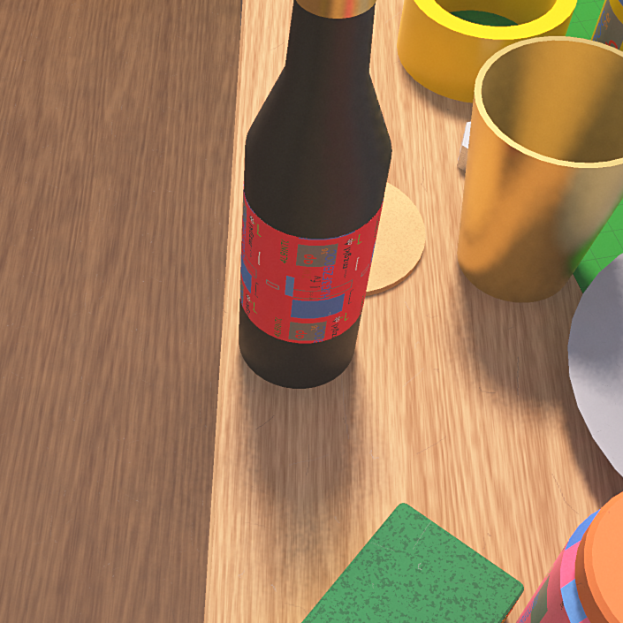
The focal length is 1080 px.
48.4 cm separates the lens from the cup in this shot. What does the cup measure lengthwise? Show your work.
Depth = 48.4 cm (as stated)
Opposite edges: (461, 270), (609, 46)
Size in the image = sqrt((609 - 461)^2 + (270 - 46)^2) = 268 px
True size = depth * size in the image / focal length = 48.4 * 268 / 1080 = 12.0 cm
